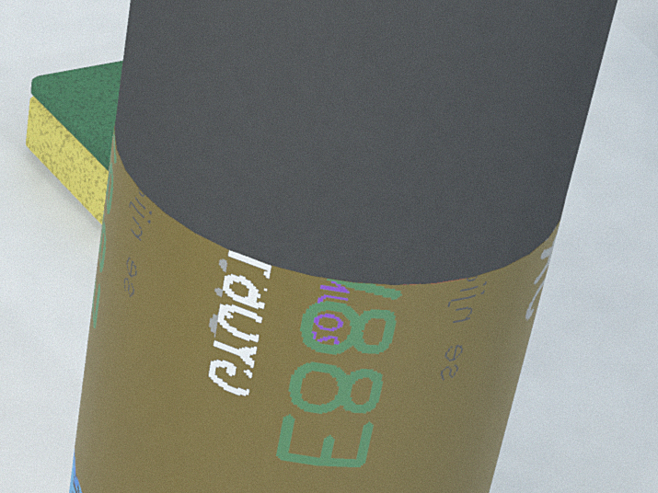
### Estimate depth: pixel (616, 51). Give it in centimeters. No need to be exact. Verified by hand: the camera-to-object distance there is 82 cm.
82 cm

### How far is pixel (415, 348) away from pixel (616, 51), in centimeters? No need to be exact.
46 cm

